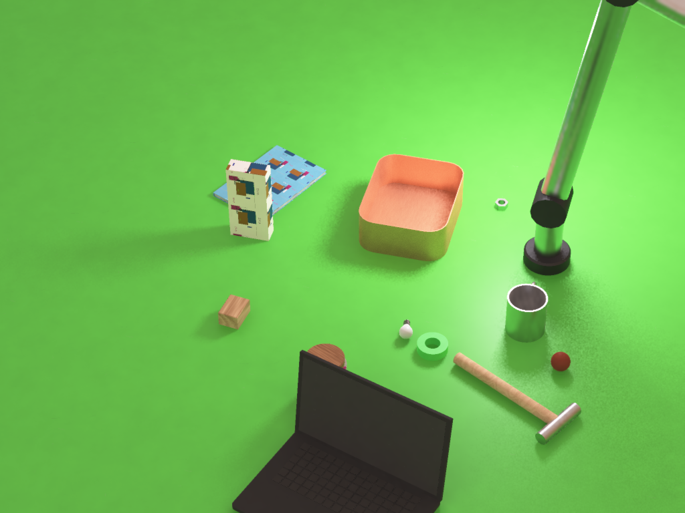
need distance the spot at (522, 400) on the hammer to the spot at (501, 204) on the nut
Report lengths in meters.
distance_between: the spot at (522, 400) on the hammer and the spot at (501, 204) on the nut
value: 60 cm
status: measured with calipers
0.6 metres
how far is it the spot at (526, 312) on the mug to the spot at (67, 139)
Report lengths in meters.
roughly 1.22 metres
